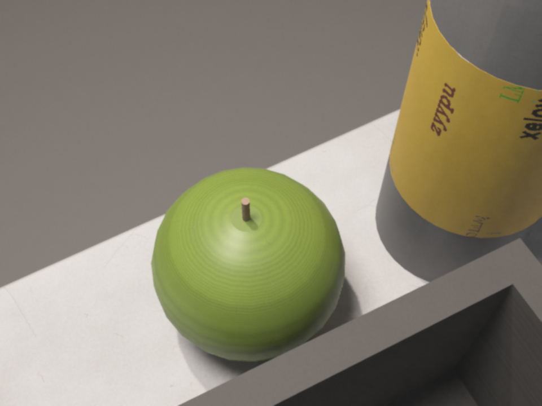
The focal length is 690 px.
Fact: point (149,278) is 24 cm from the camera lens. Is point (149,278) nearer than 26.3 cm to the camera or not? Yep
